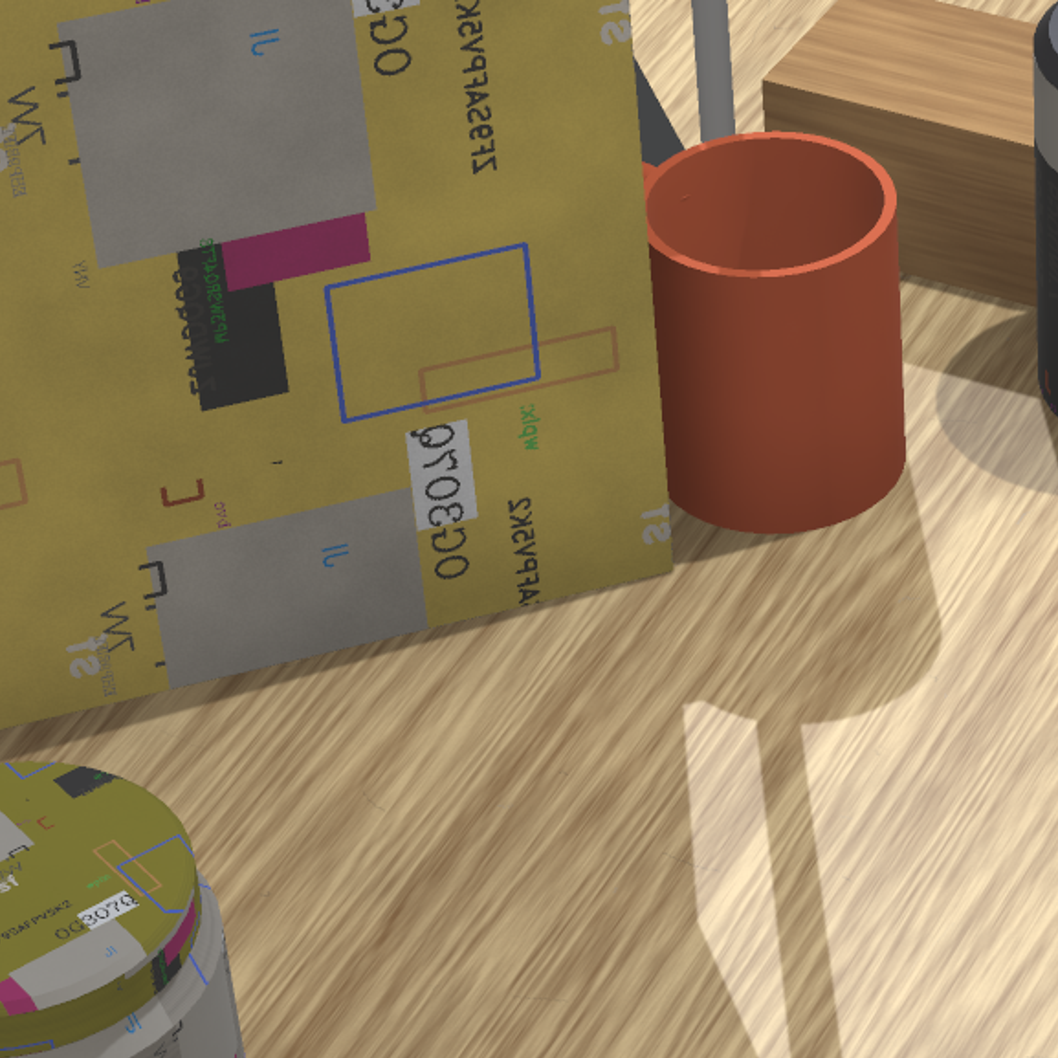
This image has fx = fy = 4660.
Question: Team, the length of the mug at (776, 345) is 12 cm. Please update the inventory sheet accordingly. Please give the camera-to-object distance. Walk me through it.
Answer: True size ≈ 12.0 cm, as given
Endpoints: (765, 133), (796, 532)
Apparent size = √((796 - 765)² + (532 - 133)²) = 400 px
Depth = focal length × true size / apparent size = 4660 × 12.0 / 400 = 139.8 cm
